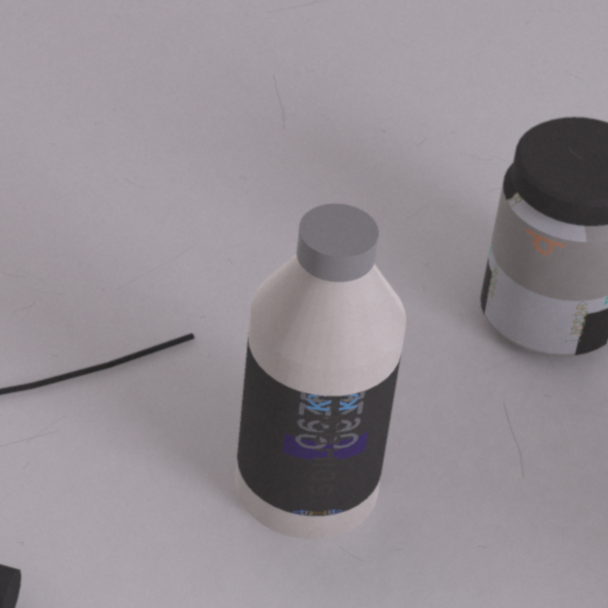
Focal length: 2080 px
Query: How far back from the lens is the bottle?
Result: 80.1 centimetres
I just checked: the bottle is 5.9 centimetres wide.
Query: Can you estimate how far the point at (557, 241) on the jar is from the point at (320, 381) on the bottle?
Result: 15.4 centimetres
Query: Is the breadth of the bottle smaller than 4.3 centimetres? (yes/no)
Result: no
